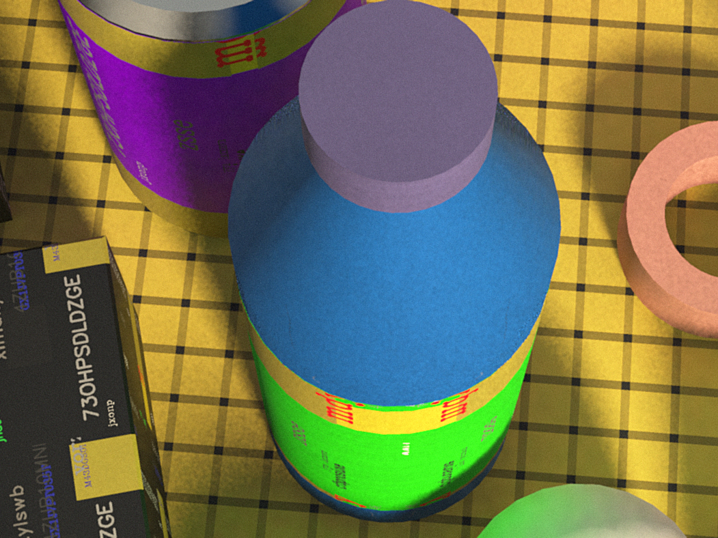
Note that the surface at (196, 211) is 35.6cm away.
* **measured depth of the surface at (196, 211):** 35.6cm.
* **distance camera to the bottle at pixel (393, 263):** 24cm.
